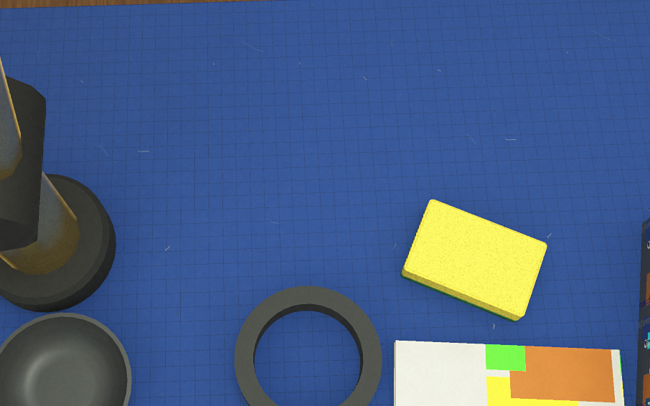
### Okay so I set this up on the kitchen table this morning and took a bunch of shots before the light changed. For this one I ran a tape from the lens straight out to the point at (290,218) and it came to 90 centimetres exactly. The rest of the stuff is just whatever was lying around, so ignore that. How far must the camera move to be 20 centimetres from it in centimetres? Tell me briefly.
That comes to 70 centimetres.

